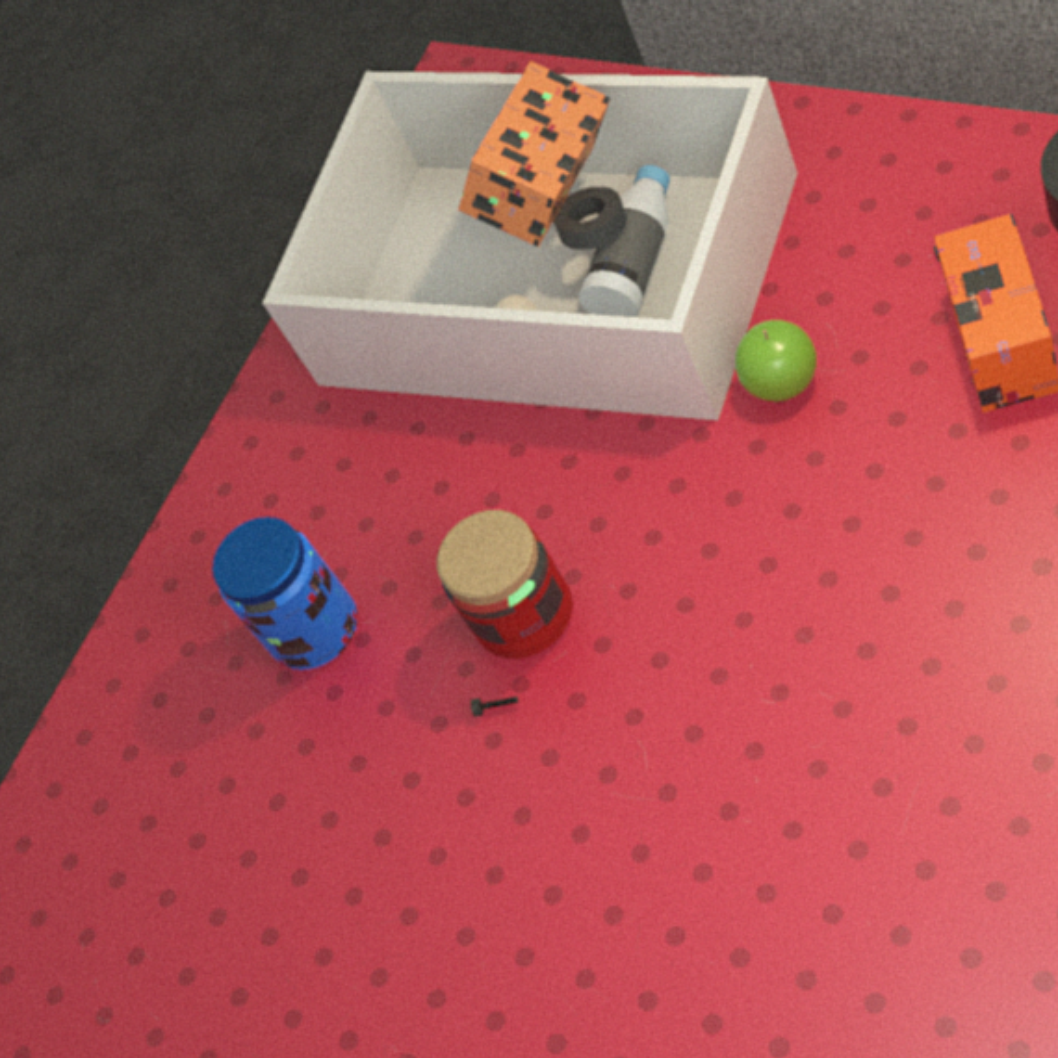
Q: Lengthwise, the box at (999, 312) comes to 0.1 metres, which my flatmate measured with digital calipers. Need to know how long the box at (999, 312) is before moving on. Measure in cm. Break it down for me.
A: Actual size = 10.0 cm, as given
No estimate is needed, so the answer is 10.0 cm.
